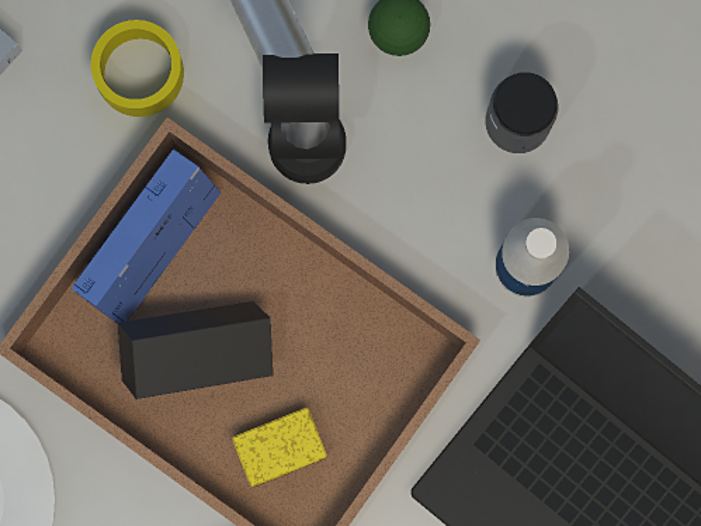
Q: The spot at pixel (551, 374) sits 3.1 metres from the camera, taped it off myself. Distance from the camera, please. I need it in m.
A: 3.1 metres
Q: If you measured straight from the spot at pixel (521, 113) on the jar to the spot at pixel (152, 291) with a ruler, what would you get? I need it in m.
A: 0.57 metres
